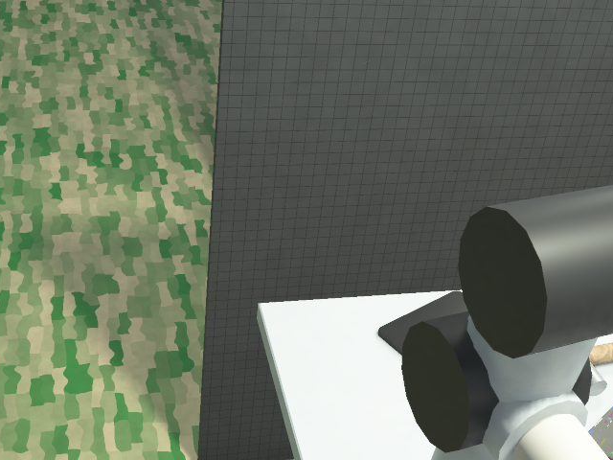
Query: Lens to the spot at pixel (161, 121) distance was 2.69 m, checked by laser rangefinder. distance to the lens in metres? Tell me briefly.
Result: The stated value is 2.69 m.
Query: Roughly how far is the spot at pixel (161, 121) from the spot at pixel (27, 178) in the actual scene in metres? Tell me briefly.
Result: I get 0.45 m.
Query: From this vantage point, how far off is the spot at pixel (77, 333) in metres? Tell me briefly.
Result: It's 1.96 m away.
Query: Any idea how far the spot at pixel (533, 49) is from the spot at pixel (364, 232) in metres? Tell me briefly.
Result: 0.37 m
